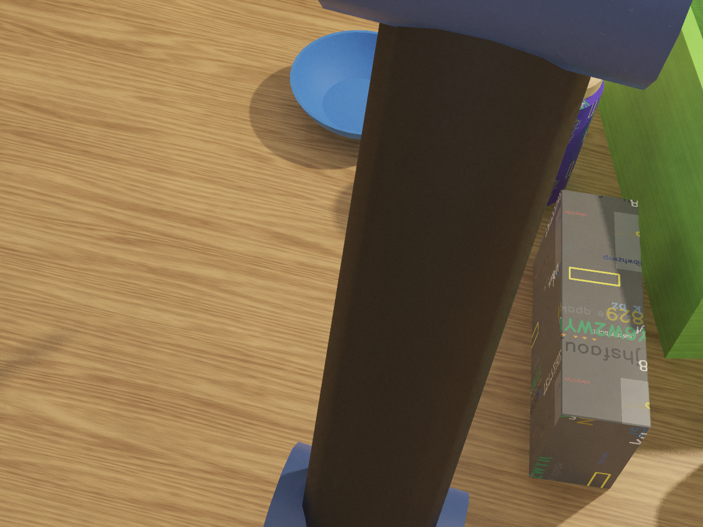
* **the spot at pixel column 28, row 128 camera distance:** 89 centimetres.
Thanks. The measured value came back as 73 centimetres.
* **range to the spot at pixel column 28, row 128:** 73 centimetres.
